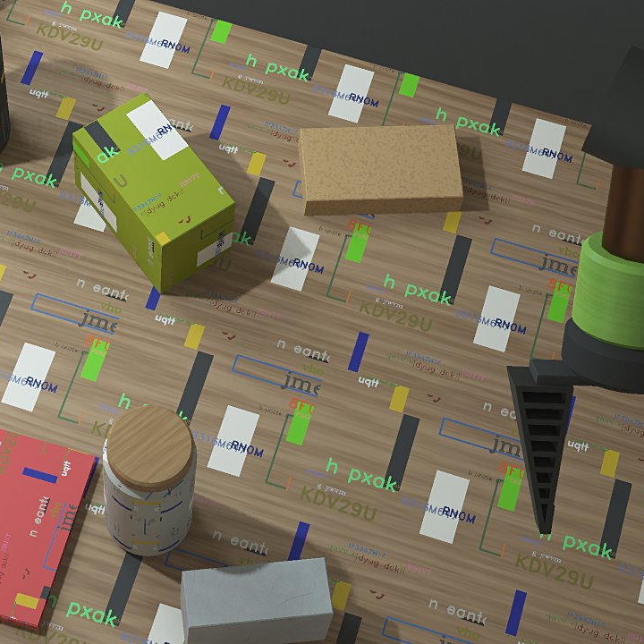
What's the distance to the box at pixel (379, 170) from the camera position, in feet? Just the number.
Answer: 4.8
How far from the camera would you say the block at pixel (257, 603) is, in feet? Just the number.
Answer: 4.1
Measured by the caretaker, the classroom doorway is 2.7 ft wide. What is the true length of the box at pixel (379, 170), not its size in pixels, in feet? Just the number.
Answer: 0.4
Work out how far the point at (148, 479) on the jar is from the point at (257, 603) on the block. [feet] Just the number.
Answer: 0.4
